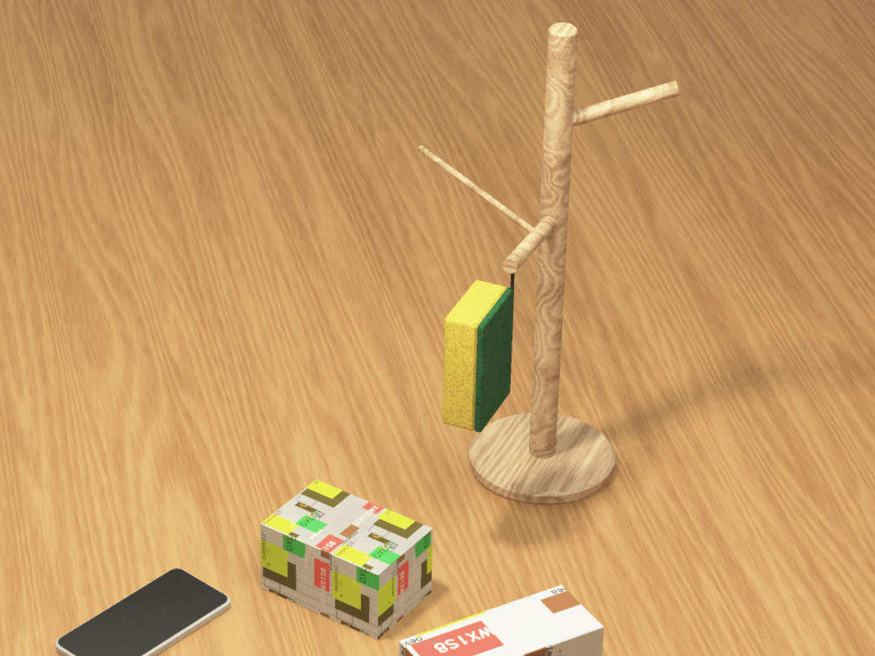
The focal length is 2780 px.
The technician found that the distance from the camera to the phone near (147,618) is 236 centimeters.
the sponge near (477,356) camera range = 233 centimeters
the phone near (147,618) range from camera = 236 centimeters
